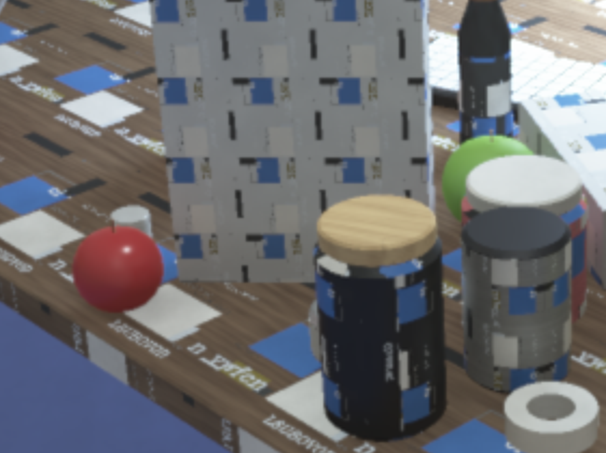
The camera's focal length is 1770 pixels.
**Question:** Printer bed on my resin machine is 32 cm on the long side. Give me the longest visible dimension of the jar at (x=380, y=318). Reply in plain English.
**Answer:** The true length of the jar at (x=380, y=318), not its pixel size, is 15.7 cm.

